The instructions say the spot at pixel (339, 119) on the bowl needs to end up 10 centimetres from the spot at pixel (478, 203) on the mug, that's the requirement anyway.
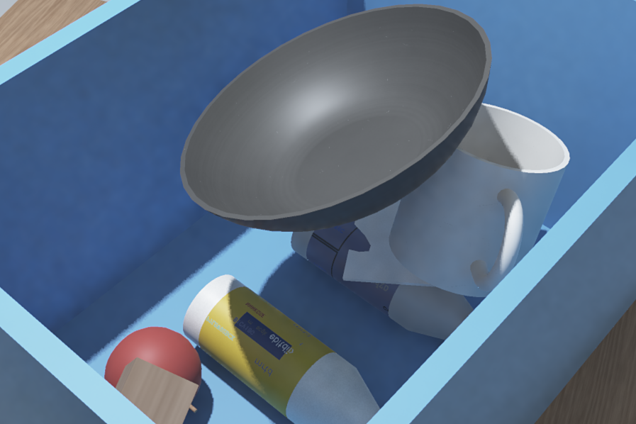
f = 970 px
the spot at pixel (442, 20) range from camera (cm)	56
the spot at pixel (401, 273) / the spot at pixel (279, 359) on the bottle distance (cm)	10
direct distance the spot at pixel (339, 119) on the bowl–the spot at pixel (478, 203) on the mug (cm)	11
